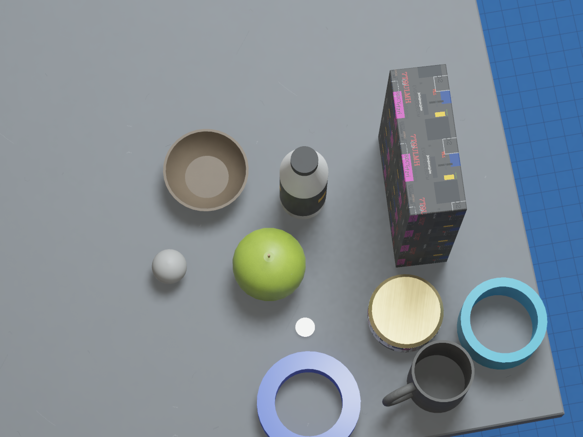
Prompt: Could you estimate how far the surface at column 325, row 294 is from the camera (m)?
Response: 2.2 m.

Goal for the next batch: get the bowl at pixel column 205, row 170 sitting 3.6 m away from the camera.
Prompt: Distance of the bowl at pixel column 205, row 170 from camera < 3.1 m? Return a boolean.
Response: True

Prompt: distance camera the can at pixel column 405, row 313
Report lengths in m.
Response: 2.1 m.

